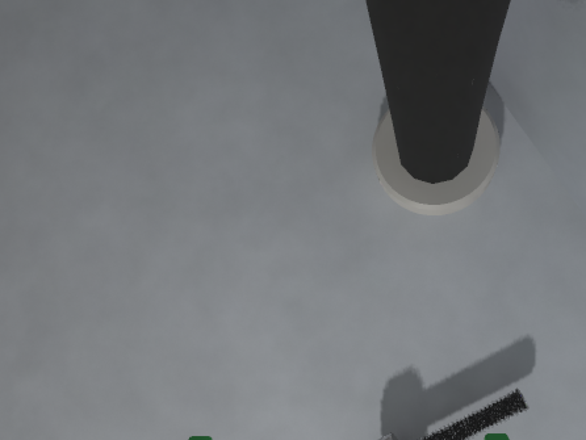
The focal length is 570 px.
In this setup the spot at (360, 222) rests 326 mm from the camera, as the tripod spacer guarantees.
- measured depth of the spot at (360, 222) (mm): 326
